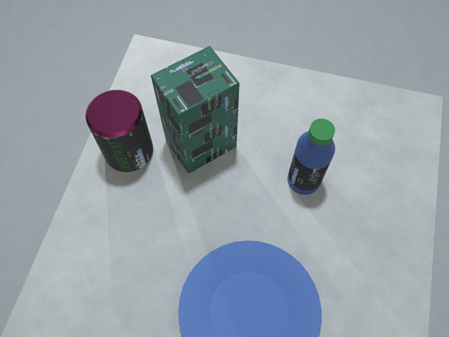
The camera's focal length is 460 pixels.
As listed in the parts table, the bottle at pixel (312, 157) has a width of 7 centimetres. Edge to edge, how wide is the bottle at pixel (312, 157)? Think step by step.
Actual span ~ 7.0 cm (given)
Answer: 7.0 cm
